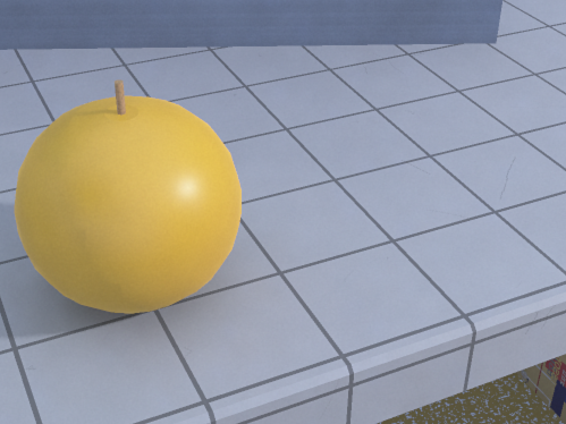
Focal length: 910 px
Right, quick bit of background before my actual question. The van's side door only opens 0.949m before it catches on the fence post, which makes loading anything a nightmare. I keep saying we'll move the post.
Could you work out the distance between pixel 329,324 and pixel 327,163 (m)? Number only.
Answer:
0.097
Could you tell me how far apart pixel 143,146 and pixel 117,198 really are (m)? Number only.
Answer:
0.017
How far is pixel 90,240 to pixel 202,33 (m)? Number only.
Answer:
0.224
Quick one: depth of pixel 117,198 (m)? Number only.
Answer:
0.252
